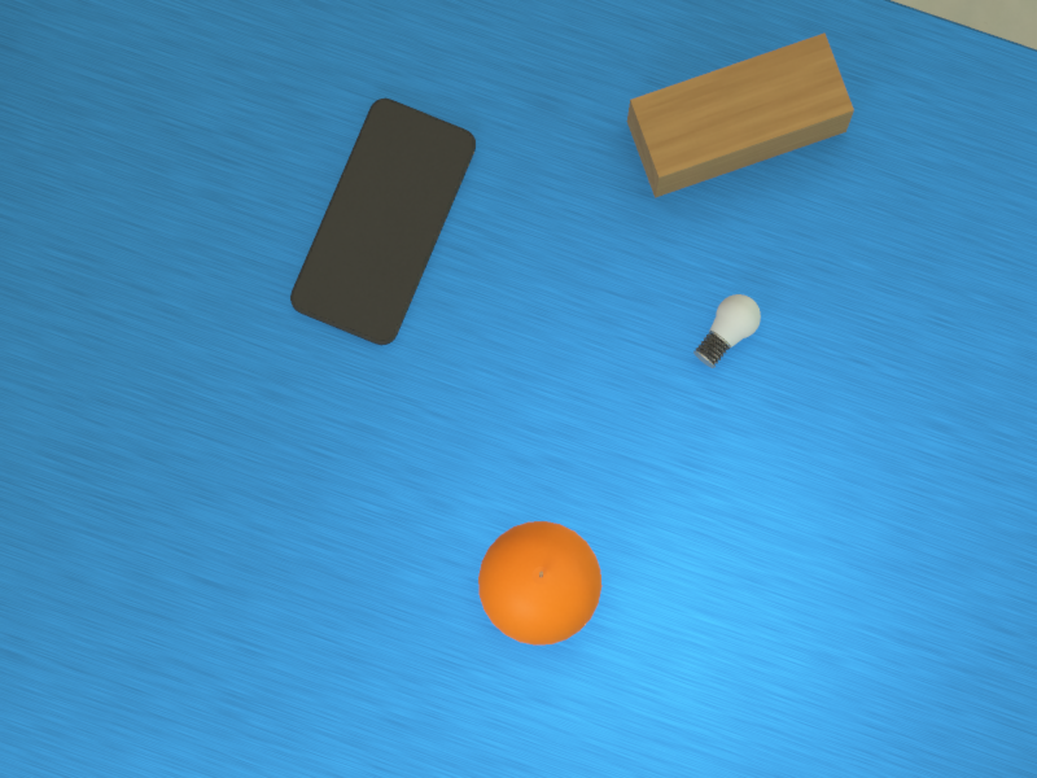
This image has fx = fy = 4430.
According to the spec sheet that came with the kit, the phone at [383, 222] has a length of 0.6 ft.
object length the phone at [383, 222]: 0.6 ft.
